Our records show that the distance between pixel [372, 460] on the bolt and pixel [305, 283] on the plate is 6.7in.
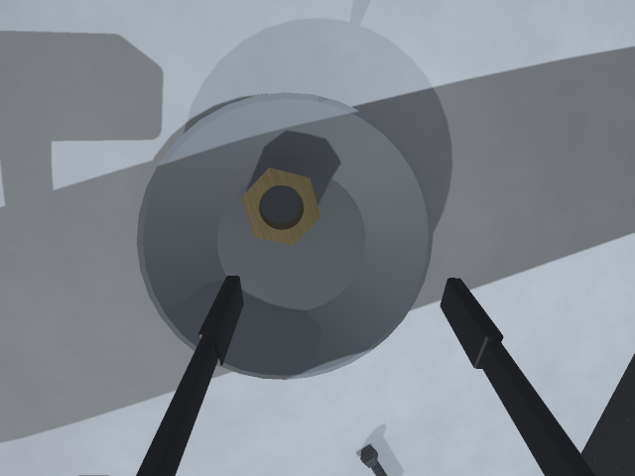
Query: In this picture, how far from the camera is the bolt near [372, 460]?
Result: about 9.4in
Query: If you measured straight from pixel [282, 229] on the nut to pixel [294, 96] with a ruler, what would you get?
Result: about 2.9in
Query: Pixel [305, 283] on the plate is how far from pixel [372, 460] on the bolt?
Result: 6.7in
